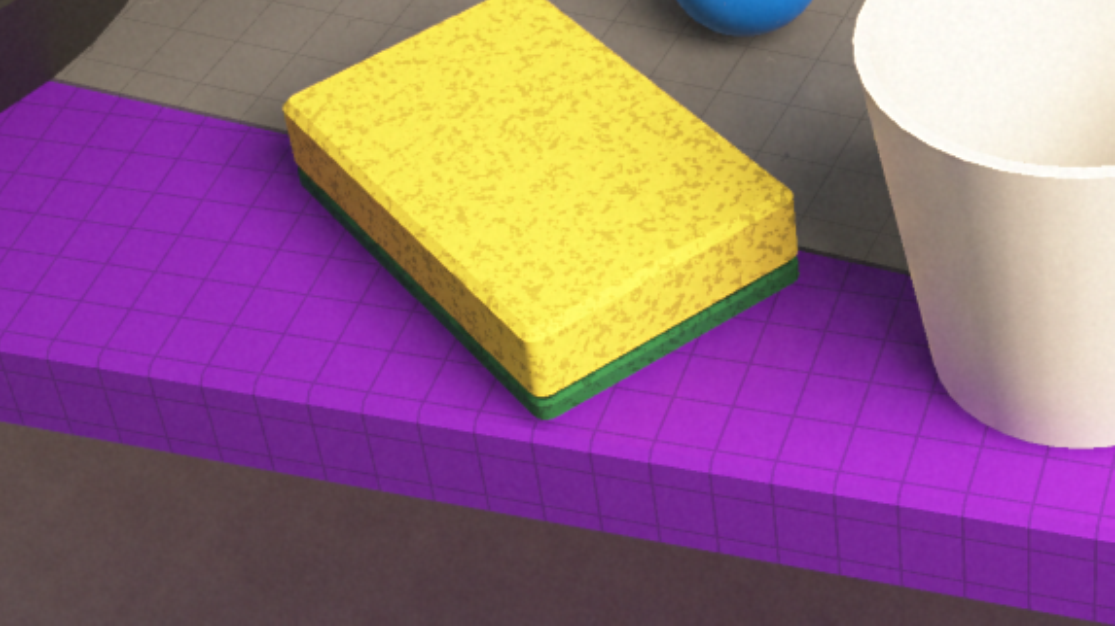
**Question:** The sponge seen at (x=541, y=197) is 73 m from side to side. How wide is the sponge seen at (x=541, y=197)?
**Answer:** 73 m can't be right. It looks like about 73 millimeters.

